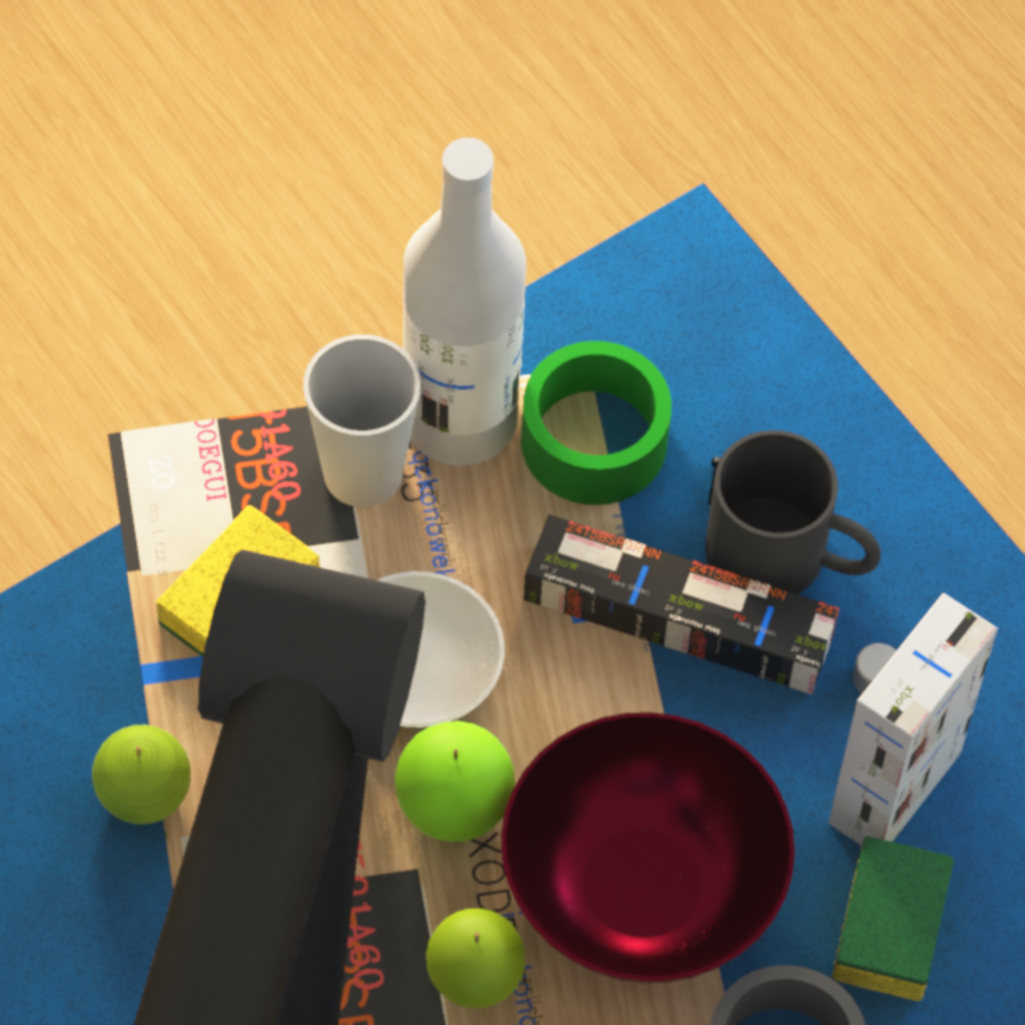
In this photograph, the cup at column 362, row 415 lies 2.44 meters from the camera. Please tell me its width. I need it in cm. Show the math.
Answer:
Depth = 244.0 cm (as stated)
Endpoints: (314, 431), (416, 407)
Apparent size = √((416 − 314)² + (431 − 407)²) = 105 px
Focal length ≈ 3890 px
Real size = depth × apparent size ÷ focal length = 244.0 × 105 ÷ 3890 = 6.6 cm
